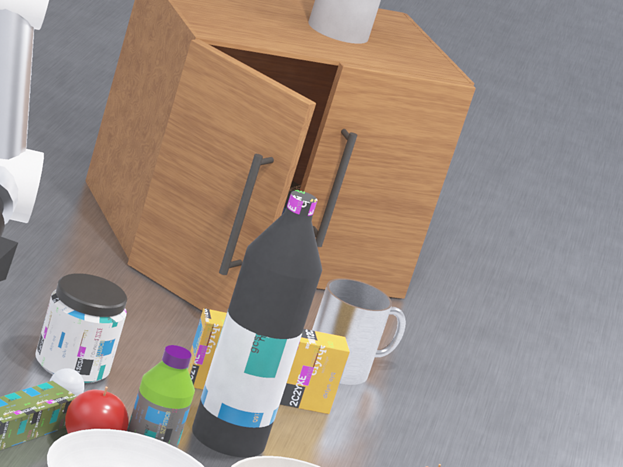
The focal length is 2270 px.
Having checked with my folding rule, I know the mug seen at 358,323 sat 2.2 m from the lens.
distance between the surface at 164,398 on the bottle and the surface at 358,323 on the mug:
0.3 m
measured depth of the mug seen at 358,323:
2.2 m
